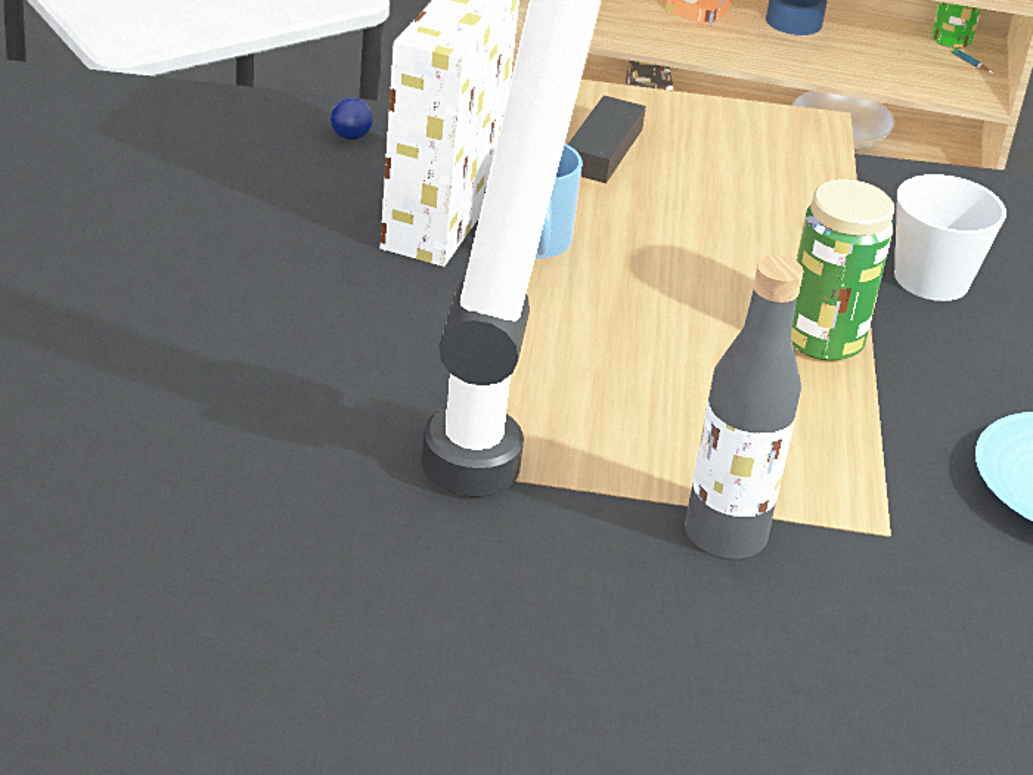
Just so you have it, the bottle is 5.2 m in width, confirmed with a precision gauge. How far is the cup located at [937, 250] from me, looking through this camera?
1.61 m
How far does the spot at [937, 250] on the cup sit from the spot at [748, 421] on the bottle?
0.4 m
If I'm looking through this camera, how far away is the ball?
1.79 m
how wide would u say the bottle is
5.2 m can't be right. It looks like about 0.06 m.
